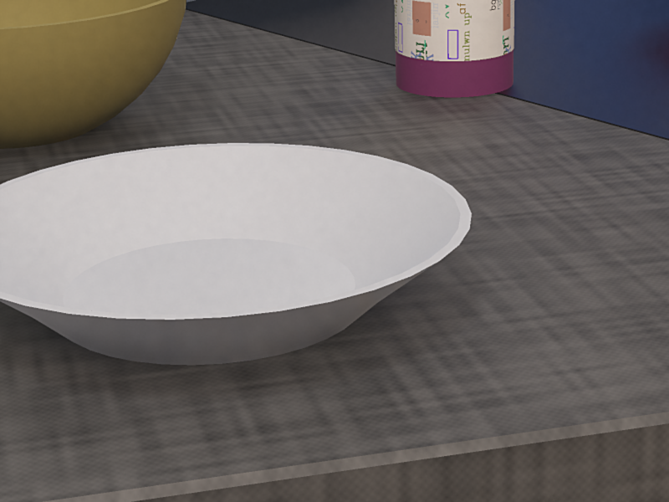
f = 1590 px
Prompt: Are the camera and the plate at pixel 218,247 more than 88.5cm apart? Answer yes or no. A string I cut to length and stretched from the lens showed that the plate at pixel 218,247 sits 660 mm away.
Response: no

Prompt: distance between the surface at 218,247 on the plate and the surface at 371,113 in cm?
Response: 23.5cm

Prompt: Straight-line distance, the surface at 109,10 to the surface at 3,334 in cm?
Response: 36.5cm

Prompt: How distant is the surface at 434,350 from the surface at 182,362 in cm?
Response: 8.9cm

